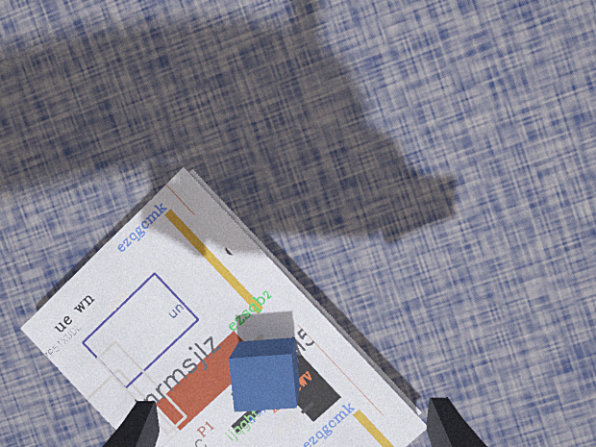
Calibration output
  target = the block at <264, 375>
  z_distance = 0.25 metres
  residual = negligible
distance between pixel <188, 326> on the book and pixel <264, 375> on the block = 0.06 metres.
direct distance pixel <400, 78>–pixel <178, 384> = 0.23 metres.
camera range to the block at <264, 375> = 0.25 metres.
